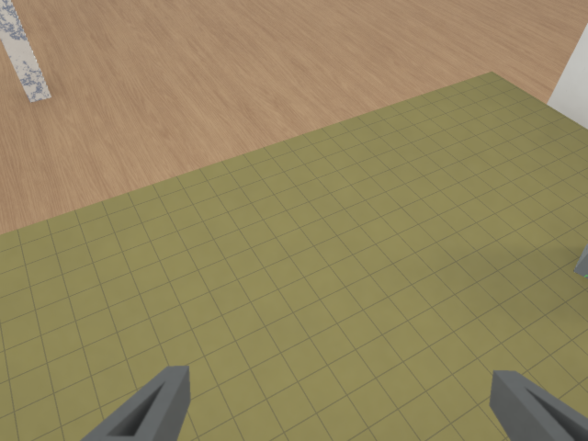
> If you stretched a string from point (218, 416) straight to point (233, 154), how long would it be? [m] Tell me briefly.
Around 1.736 m.
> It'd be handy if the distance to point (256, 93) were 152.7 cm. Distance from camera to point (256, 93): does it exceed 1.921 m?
yes
